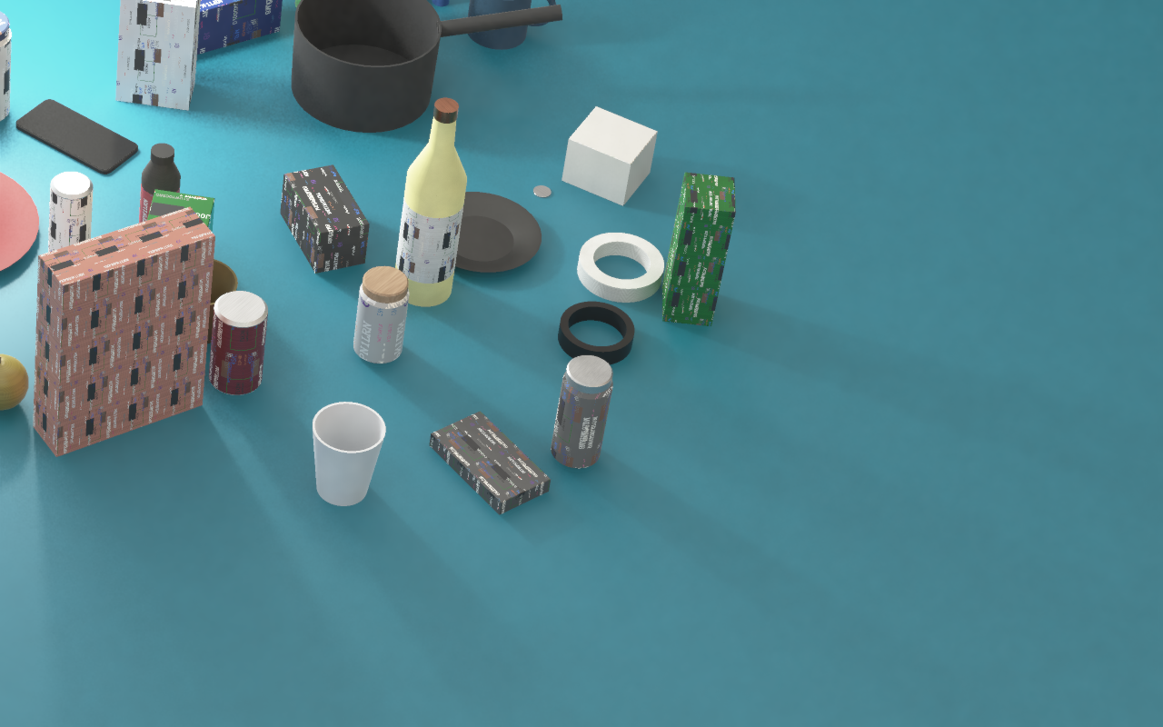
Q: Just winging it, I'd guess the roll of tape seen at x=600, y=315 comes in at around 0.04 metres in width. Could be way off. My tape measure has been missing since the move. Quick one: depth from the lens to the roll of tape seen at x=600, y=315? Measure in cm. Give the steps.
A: Real span: about 9.4 cm
Edges: (560, 325), (633, 337)
Apparent span = sqrt((633 - 560)^2 + (337 - 325)^2) = 74 px
Focal length: about 3360 px
Distance = focal length * real span / apparent span = 3360 * 9.4 / 74 = 426.8 cm
